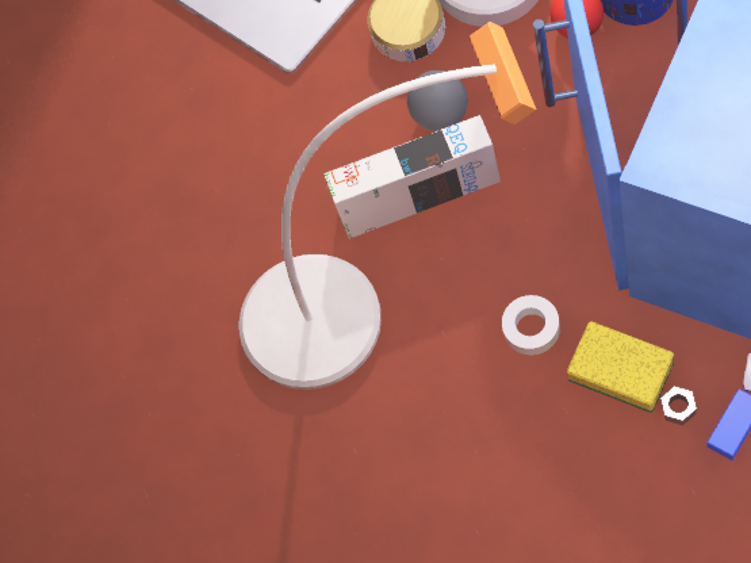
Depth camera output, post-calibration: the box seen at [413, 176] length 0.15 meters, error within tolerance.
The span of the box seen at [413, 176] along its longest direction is 0.15 meters.
